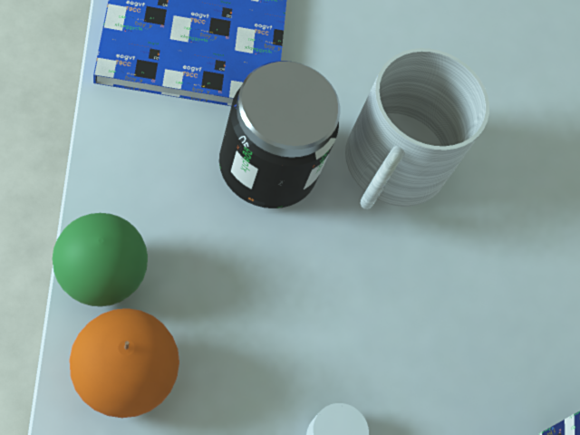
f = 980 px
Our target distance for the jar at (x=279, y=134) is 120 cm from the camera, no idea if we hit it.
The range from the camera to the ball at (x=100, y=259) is 66.5 cm.
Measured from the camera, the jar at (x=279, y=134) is 69.4 cm away.
